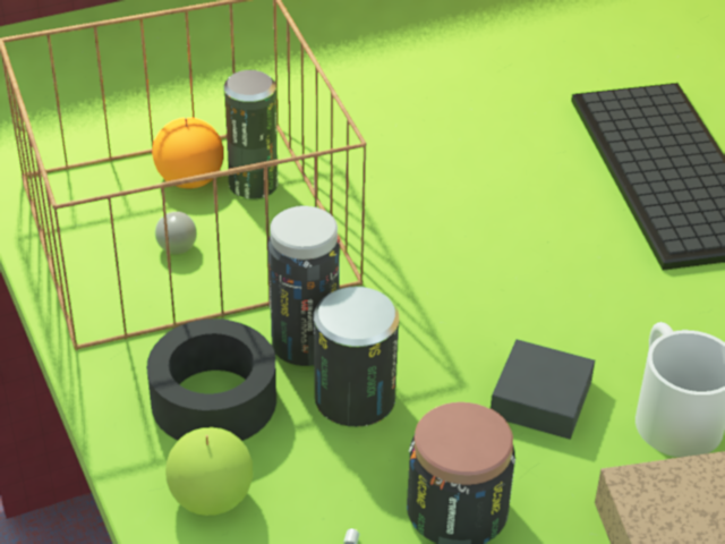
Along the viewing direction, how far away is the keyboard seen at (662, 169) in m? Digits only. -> 1.61
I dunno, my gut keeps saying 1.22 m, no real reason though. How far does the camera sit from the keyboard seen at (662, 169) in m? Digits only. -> 1.61
